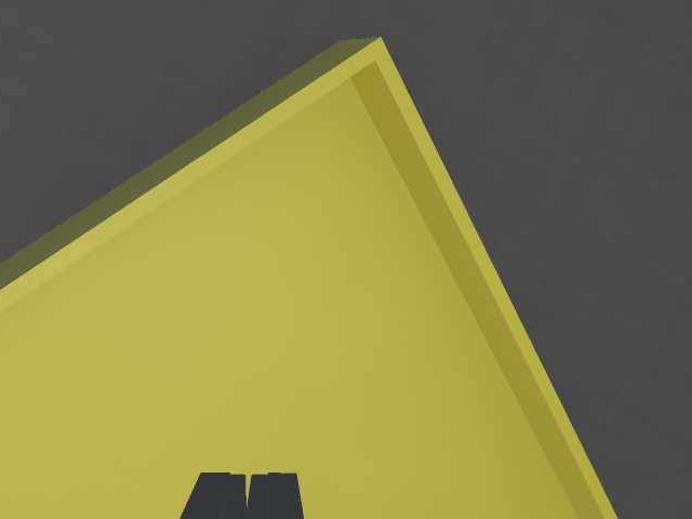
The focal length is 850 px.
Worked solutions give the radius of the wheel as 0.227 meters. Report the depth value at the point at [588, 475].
About 0.186 meters.
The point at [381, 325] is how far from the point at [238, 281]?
Looks like 0.032 meters.
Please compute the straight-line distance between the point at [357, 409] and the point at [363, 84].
Around 0.065 meters, point to point.
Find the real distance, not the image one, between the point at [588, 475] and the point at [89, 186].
Around 0.121 meters, point to point.
